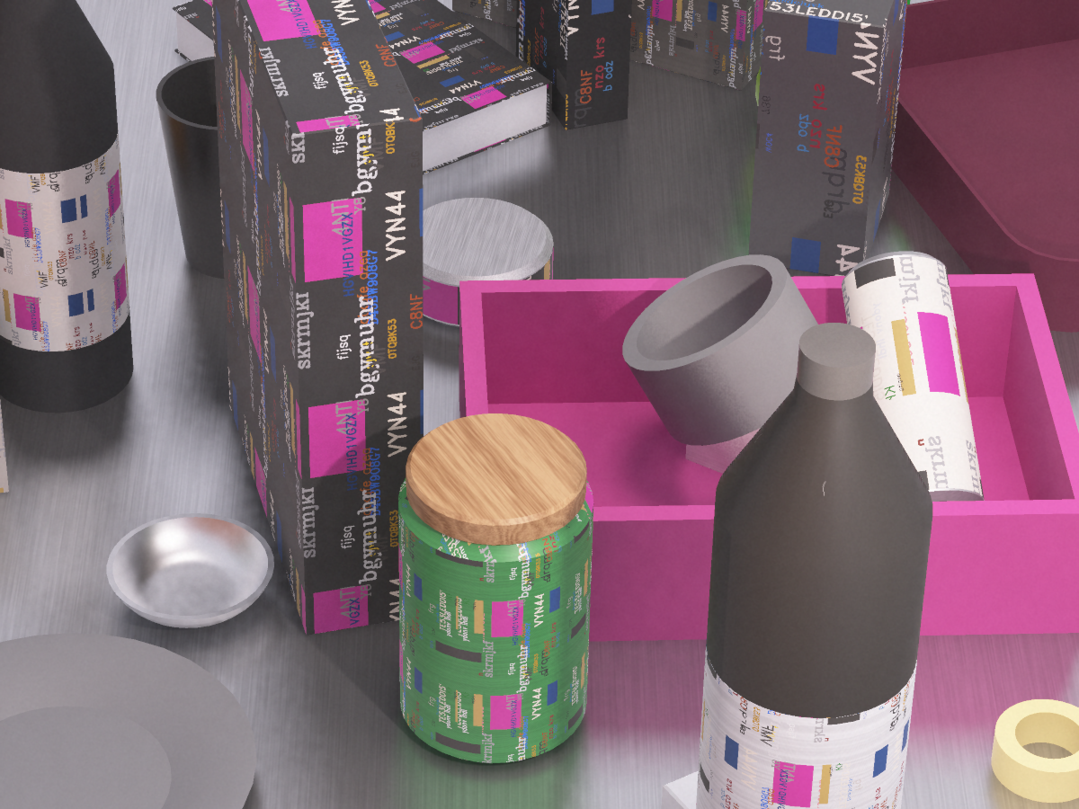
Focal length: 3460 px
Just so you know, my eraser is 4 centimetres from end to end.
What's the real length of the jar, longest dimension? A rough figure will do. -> 16 centimetres.
